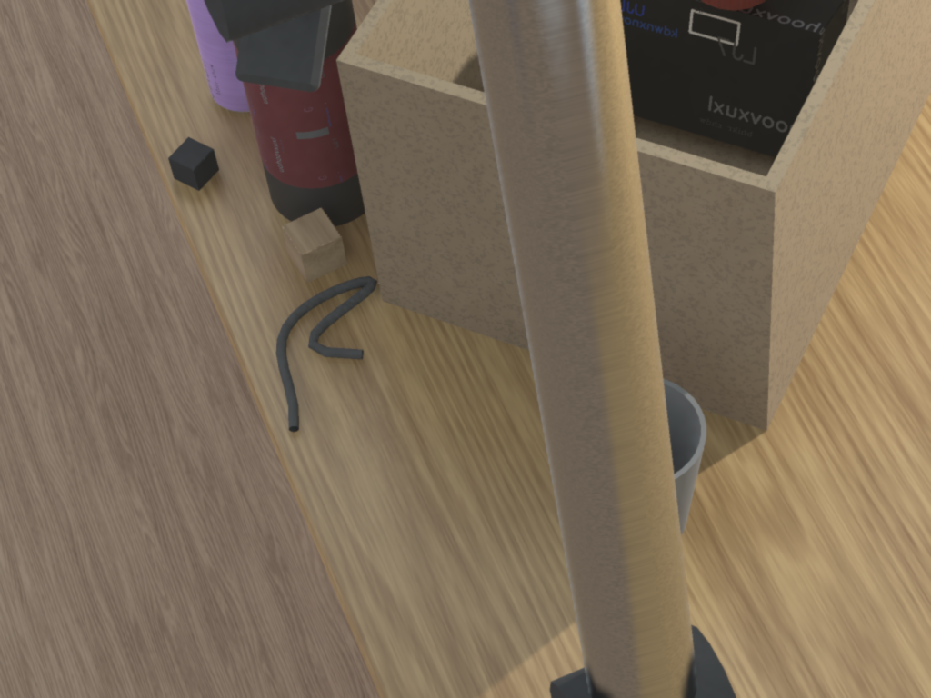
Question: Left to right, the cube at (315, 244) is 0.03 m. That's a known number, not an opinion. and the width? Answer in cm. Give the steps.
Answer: True size = 3.0 cm (as stated)
Answer: 3.0 cm
